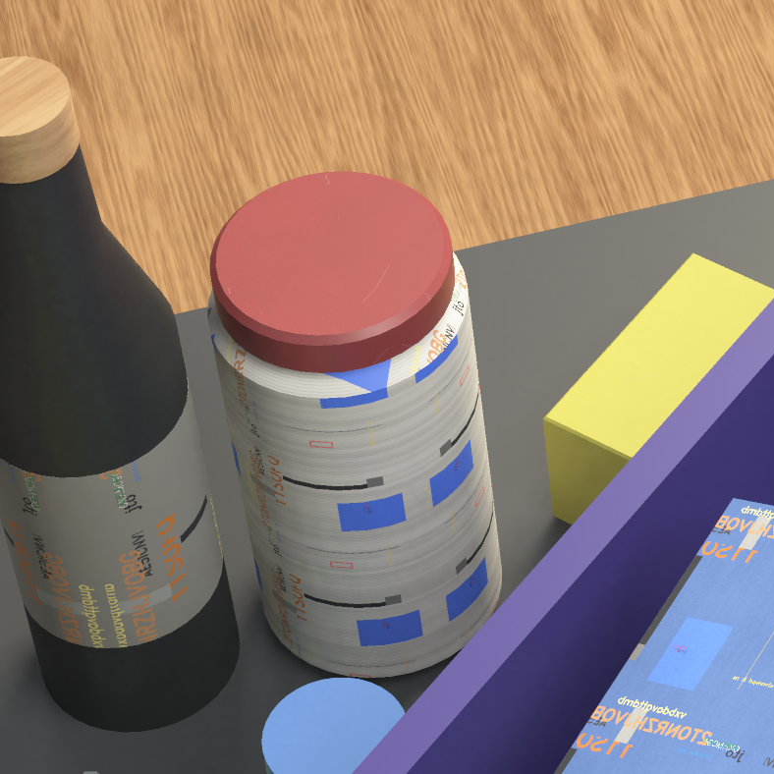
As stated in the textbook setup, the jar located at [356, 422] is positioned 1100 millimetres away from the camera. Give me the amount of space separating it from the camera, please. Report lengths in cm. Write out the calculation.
Depth = 110.0 cm (your figure)
So the depth is 110.0 cm.
